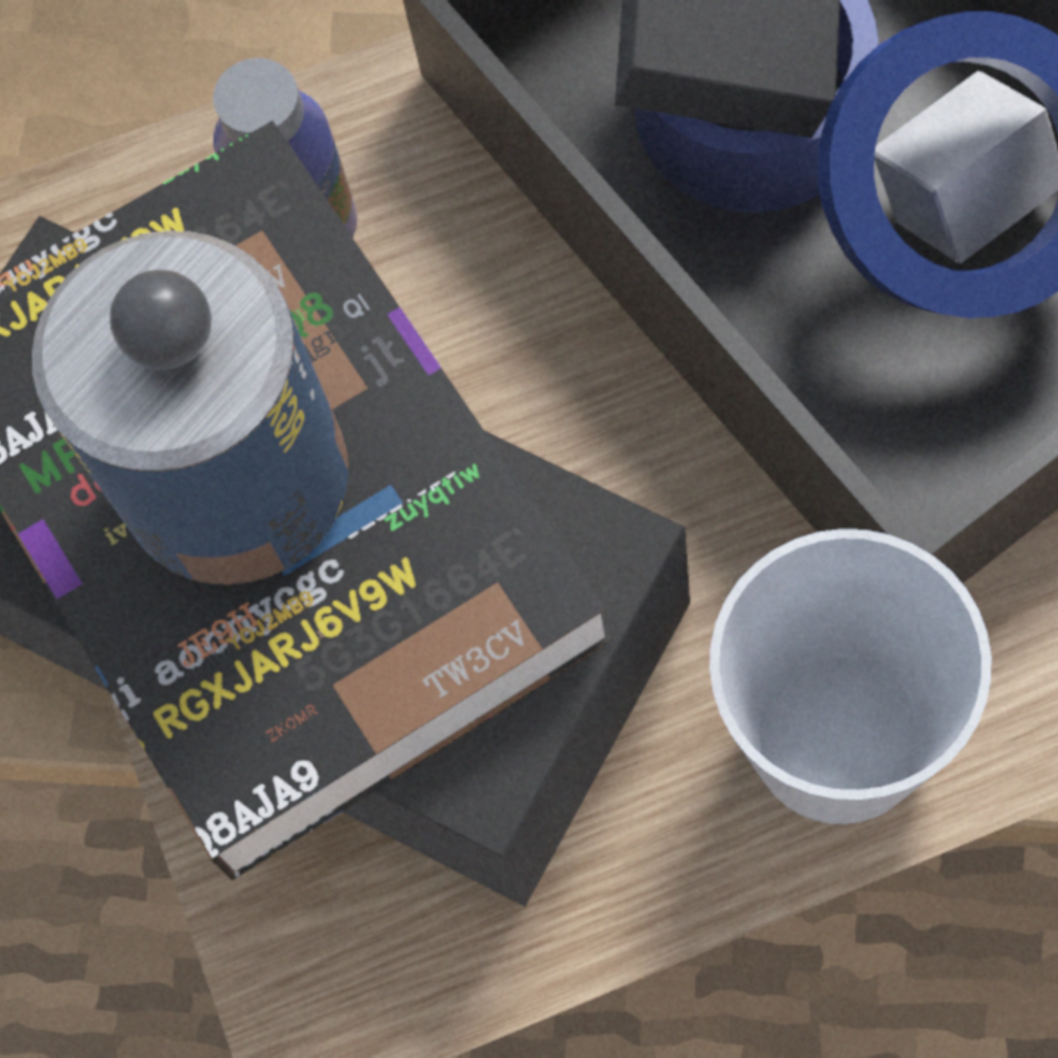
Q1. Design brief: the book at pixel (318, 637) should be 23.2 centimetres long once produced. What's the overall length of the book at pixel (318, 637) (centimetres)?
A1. about 21.5 centimetres

